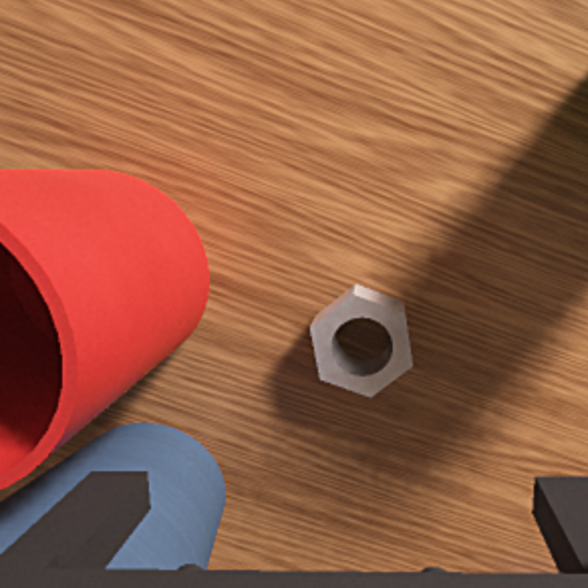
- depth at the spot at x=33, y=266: 4.5 inches.
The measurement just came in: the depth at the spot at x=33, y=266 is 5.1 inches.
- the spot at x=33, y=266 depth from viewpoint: 5.1 inches.
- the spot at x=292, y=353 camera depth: 8.9 inches.
